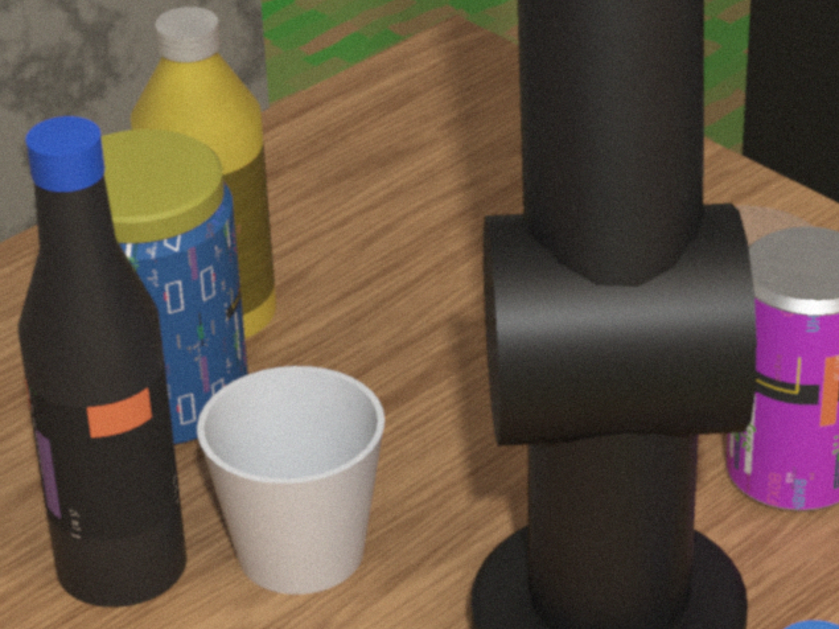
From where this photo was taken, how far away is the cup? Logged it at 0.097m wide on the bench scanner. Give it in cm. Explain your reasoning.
Actual span = 9.7 cm (as stated)
Endpoints: (221, 503), (378, 452)
Apparent span = √((378 - 221)² + (503 - 452)²) = 165 px
Focal length ≈ 2530 px
Depth = focal length × actual span / apparent span = 2530 × 9.7 / 165 = 148.7 cm
